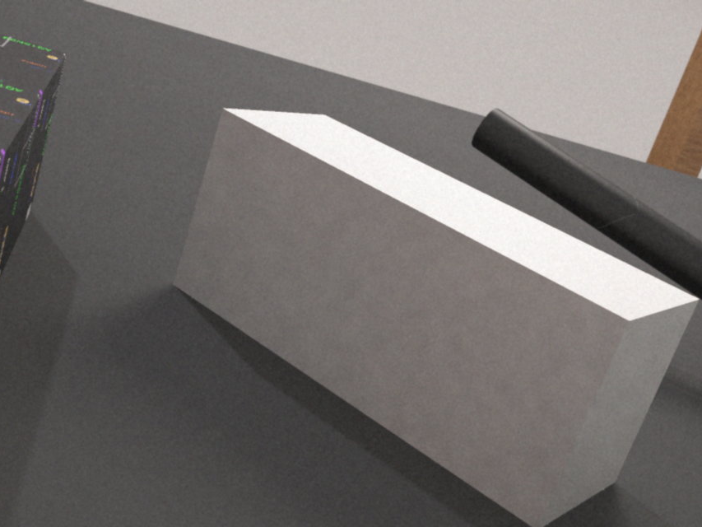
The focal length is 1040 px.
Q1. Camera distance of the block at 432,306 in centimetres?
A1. 31.2 cm.

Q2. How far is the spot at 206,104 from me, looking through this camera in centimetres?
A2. 67 cm.

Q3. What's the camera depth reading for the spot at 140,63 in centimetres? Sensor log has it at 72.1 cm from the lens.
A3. 72.1 cm.

